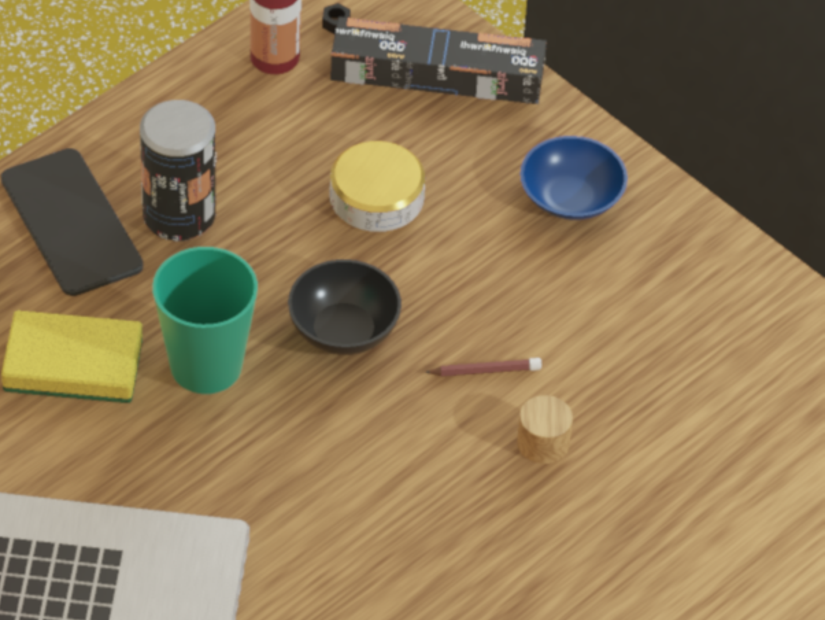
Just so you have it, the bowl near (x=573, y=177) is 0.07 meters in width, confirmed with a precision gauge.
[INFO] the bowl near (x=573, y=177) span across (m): 0.07
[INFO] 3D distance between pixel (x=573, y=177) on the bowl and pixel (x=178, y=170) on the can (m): 0.28
